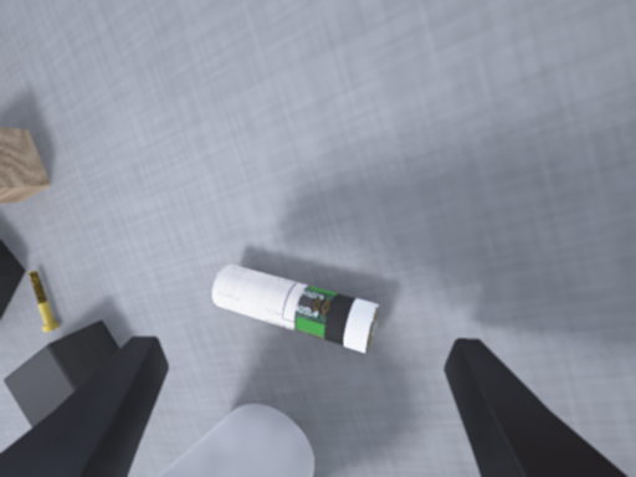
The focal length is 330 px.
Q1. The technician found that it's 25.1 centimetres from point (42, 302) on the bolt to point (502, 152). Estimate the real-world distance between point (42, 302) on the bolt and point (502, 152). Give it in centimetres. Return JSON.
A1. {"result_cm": 25.1}

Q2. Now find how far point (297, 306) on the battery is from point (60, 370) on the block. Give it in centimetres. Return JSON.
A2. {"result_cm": 13.2}

